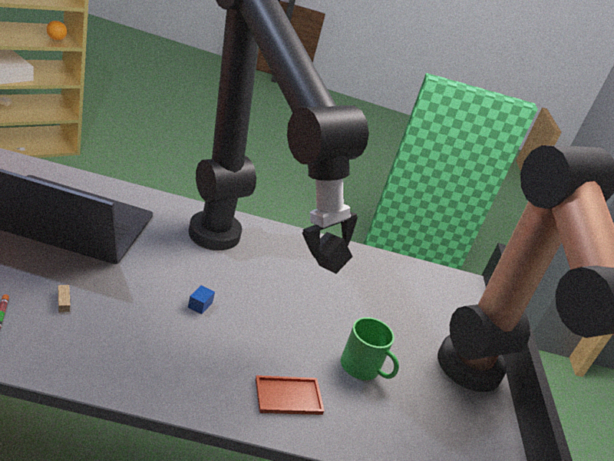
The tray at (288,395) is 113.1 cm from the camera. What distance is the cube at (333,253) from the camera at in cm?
~110.6 cm

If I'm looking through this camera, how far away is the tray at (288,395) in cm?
113.1 cm

